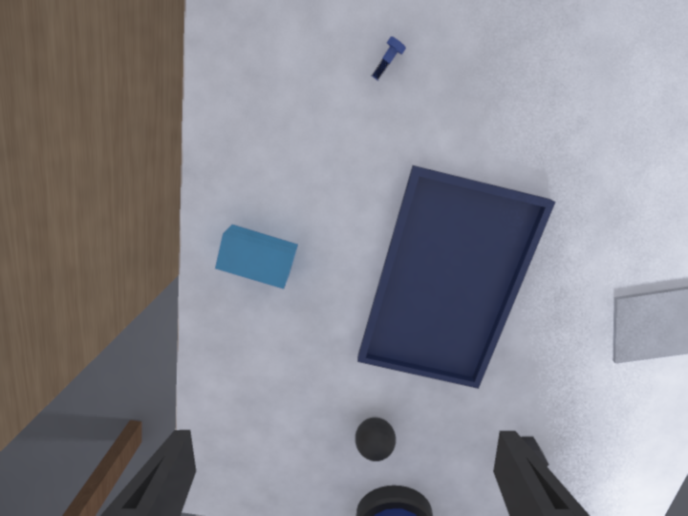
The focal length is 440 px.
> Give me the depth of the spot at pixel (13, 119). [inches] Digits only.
20.7
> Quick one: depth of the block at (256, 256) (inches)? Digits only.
15.2
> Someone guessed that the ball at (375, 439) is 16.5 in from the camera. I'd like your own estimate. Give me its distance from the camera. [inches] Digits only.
17.3
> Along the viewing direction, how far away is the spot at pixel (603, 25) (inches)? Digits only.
13.4
